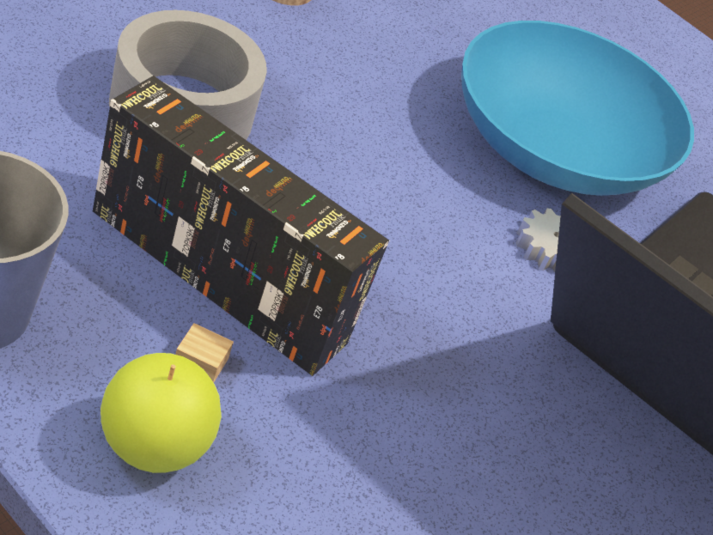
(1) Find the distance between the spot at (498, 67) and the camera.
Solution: 99.5 centimetres
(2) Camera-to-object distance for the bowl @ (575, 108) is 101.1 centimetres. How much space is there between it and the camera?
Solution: 101.1 centimetres
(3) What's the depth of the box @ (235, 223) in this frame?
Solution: 73.1 centimetres
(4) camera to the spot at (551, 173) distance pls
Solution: 89 centimetres
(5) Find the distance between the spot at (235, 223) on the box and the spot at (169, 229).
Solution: 5.7 centimetres
